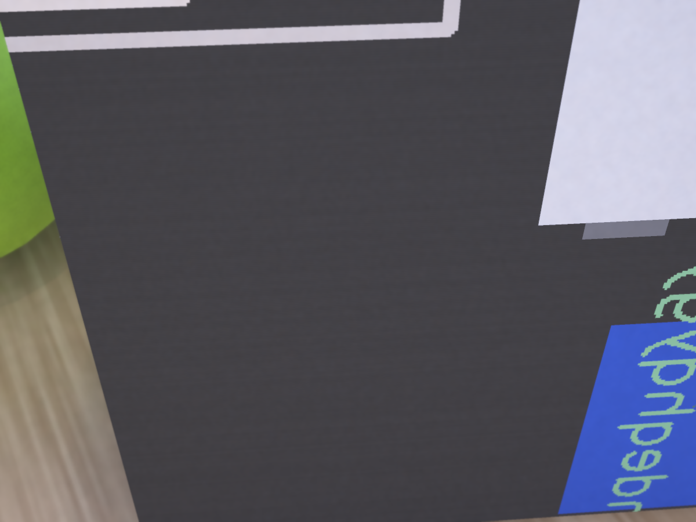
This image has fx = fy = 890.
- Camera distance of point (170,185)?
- Approximately 115 mm
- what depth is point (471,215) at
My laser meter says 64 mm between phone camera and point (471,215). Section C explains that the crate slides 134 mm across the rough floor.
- 64 mm
